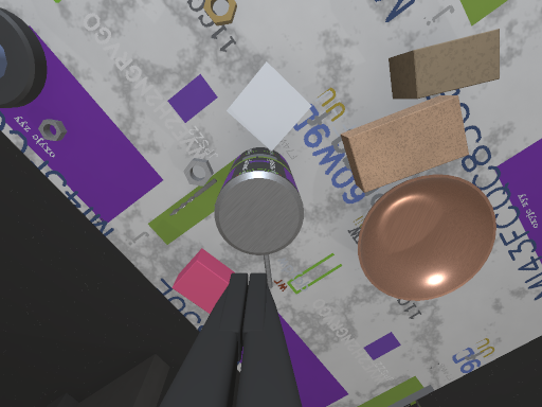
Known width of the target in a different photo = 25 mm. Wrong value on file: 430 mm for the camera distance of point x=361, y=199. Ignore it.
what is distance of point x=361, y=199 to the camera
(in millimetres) 354
